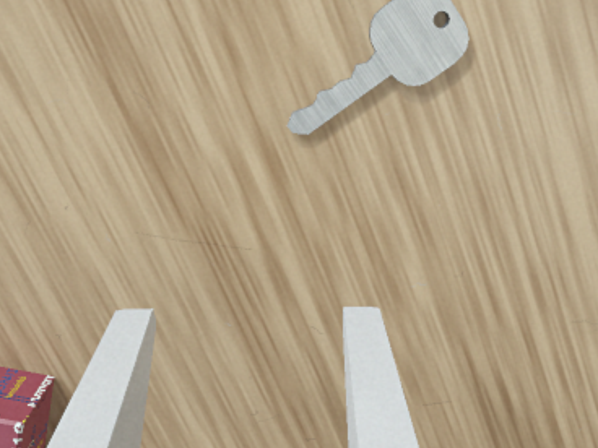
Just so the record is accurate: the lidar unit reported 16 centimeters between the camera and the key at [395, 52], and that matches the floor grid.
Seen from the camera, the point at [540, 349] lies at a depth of 19 centimeters.
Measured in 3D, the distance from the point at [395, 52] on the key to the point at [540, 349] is 9.9 centimeters.
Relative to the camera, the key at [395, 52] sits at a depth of 16 centimeters.
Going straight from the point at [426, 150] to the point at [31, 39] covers 10.5 centimeters.
